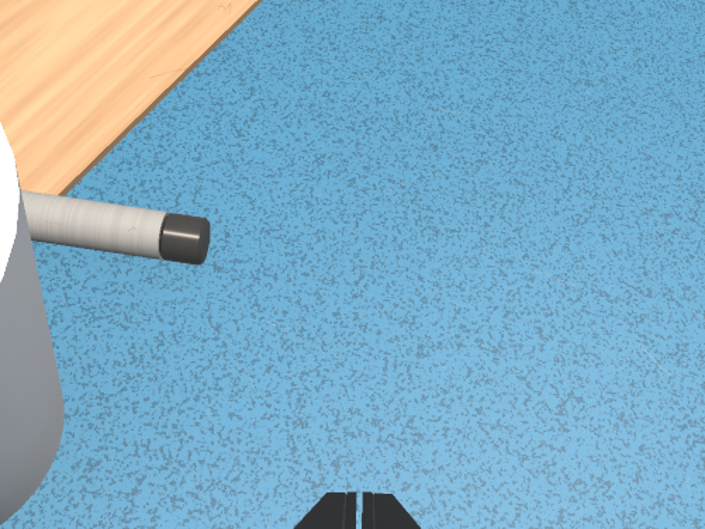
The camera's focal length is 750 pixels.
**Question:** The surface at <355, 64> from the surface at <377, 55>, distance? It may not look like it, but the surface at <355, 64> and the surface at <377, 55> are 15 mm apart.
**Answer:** I get 15 mm.

